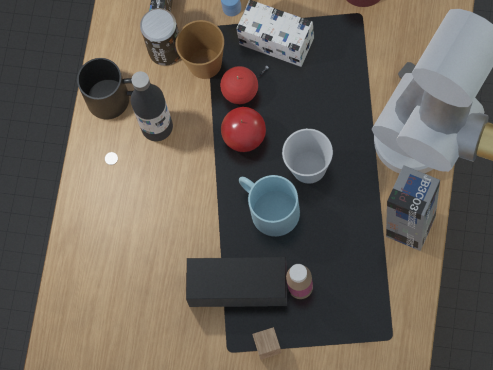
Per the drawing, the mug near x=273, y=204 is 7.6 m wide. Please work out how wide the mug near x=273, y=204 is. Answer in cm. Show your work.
7.6 m can't be right, so I'll go by the picture.
Depth ~ 293.8 cm
Edge pixels: (250, 210), (297, 193)
Apparent size = sqrt((297 - 250)**2 + (210 - 193)**2) = 50 px
Focal length ~ 1630 px
Actual size = depth * apparent size / focal length = 293.8 * 50 / 1630 = 9.0 cm
